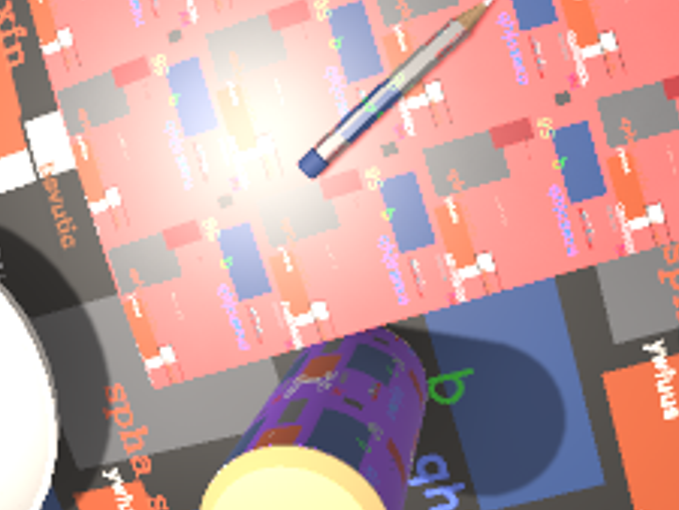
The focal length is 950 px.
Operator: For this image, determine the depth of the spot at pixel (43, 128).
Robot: ~374 mm
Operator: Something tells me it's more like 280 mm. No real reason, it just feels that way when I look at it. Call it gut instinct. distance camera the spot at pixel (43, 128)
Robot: ~374 mm
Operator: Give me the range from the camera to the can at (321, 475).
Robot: ~236 mm
